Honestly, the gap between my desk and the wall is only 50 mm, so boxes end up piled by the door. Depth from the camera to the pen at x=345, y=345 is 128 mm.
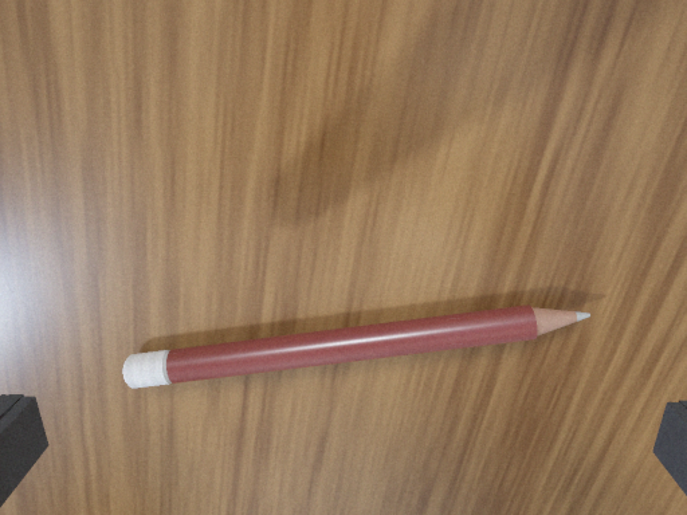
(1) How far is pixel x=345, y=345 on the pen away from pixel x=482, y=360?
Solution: 41 mm
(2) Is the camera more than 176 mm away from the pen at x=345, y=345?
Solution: no
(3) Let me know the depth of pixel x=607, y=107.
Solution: 112 mm
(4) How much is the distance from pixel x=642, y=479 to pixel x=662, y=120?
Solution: 115 mm
